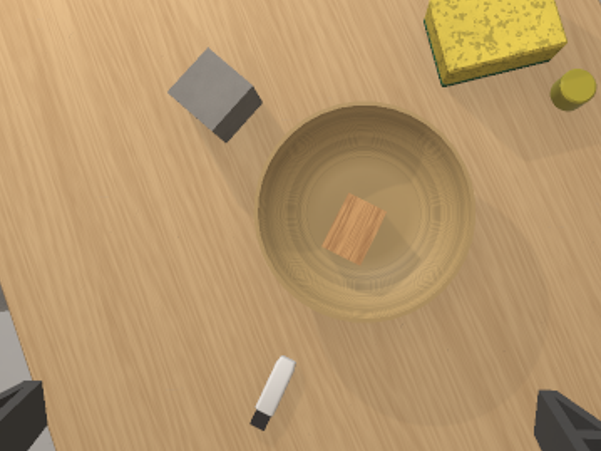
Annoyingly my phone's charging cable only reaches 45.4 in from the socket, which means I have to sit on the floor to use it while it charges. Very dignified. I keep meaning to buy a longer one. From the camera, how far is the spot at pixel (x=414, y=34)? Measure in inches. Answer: 16.7
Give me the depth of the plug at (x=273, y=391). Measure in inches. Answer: 16.2
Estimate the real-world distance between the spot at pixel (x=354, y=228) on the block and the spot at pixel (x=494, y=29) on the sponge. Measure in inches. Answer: 7
